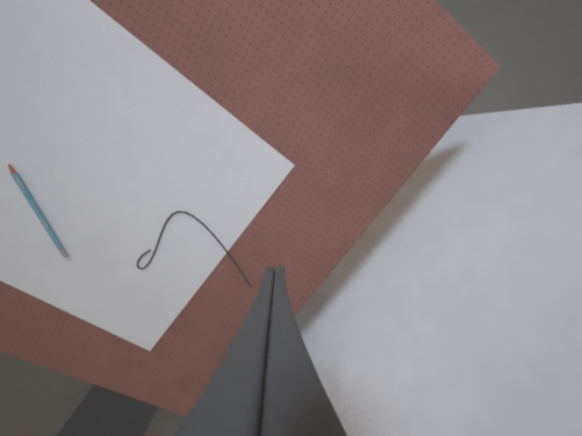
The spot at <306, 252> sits 365 millimeters from the camera.
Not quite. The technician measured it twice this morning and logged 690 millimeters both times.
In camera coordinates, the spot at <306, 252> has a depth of 690 millimeters.
